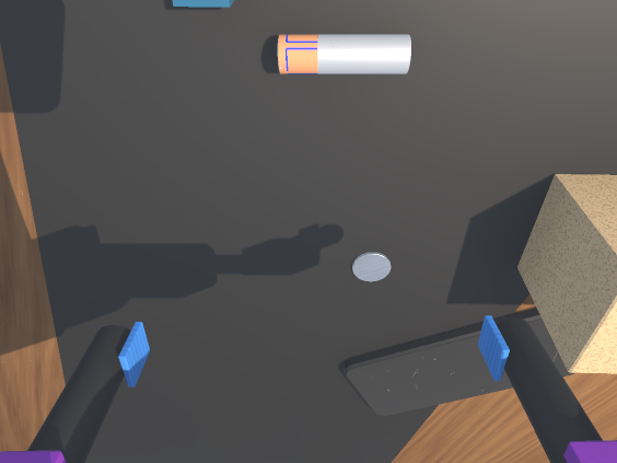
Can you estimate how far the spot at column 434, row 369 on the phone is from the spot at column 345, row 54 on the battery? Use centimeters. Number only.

22.1

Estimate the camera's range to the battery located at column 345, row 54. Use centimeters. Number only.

16.3

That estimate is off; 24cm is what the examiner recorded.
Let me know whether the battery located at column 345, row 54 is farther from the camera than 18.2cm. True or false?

true

